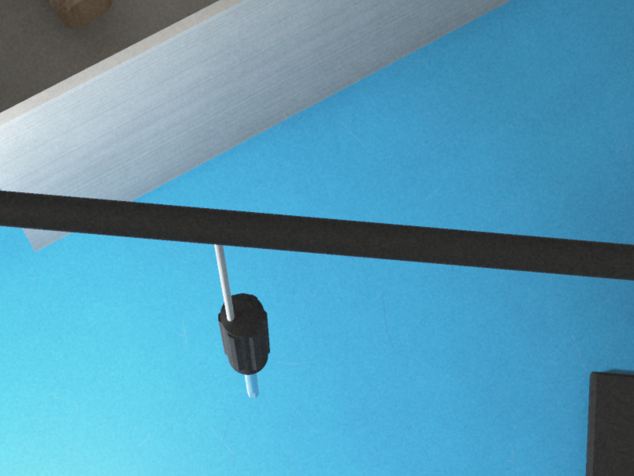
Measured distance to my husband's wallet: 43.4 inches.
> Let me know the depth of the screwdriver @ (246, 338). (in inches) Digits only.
19.1
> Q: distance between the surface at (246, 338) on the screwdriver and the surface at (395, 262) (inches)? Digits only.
15.6
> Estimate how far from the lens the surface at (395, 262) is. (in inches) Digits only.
34.5
